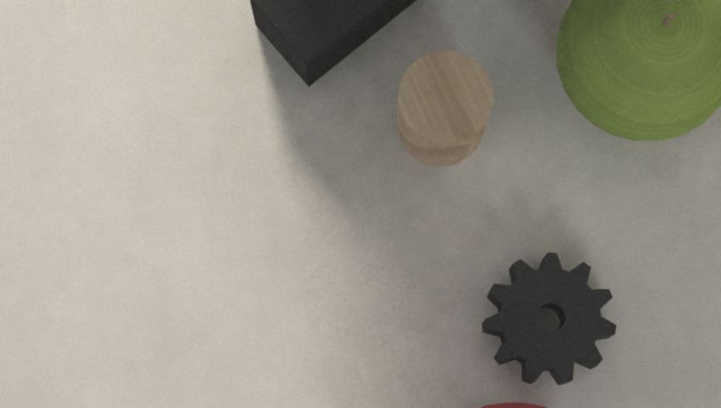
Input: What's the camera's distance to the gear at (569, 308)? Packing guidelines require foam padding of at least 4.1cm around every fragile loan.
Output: 59cm
